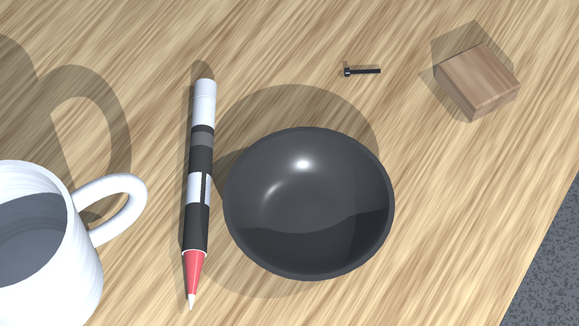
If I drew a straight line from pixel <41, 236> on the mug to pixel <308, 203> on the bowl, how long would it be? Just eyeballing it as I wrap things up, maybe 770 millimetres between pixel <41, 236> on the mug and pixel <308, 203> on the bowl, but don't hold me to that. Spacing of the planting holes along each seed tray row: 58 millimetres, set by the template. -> 149 millimetres
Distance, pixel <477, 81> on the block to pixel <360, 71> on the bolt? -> 72 millimetres
